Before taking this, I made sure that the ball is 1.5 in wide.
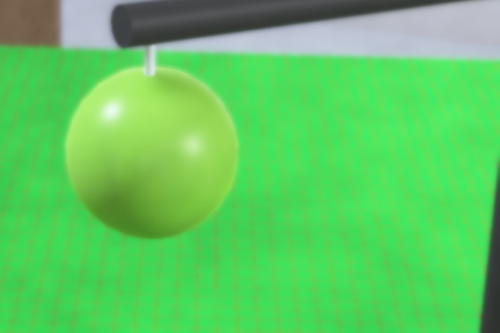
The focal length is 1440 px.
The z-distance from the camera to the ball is 12.2 in.
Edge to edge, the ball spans 1.5 in.
